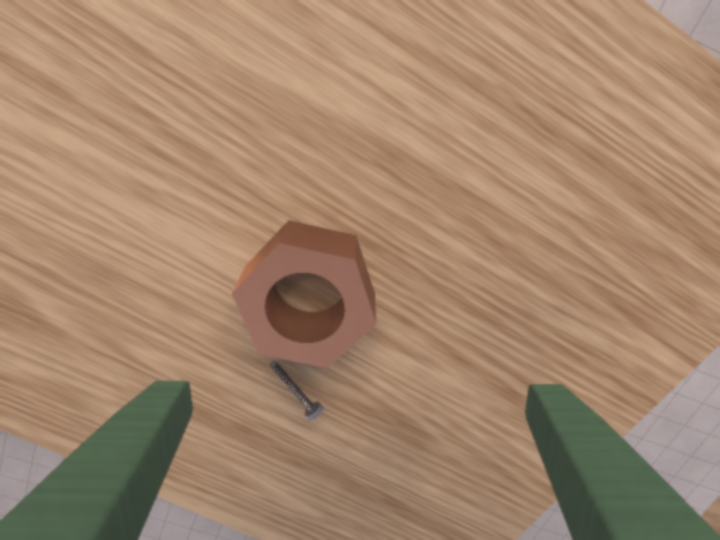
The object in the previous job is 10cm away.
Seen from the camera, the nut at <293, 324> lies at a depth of 17.9cm.
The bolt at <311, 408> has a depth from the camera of 20cm.
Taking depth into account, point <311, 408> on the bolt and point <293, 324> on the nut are 3.9cm apart.
